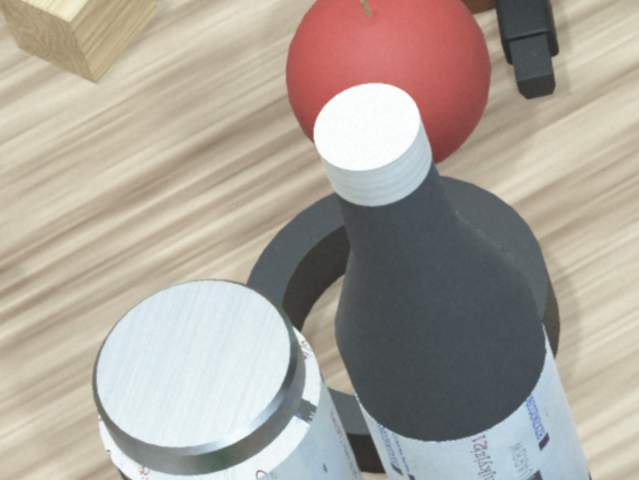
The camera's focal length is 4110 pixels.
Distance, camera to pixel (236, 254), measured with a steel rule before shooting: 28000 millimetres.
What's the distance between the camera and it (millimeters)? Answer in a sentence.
Roughly 1422 millimetres. The 28000 millimetres figure must have the wrong number or unit.
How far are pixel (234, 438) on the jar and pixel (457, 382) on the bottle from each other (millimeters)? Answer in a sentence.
The distance is about 72 millimetres.
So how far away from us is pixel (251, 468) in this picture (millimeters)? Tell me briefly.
1232 millimetres.
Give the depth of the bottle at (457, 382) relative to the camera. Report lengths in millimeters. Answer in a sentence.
The bottle at (457, 382) sits about 1196 millimetres away.
